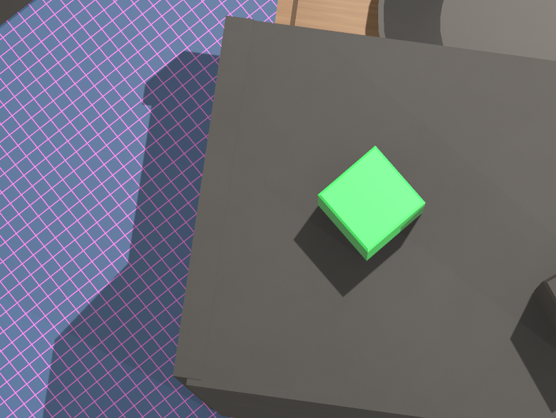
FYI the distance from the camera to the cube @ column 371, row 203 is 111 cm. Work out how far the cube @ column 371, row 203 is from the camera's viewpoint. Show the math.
Depth = 111.0 cm (given)
Answer: 111.0 cm
